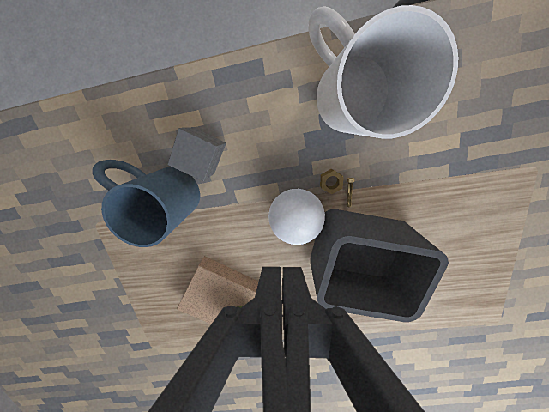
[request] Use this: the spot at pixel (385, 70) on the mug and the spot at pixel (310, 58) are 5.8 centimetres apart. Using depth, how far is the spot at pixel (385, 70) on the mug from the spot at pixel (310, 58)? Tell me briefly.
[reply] Straight line: 5.8 centimetres.
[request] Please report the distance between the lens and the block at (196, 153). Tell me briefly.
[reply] 17.5 centimetres.
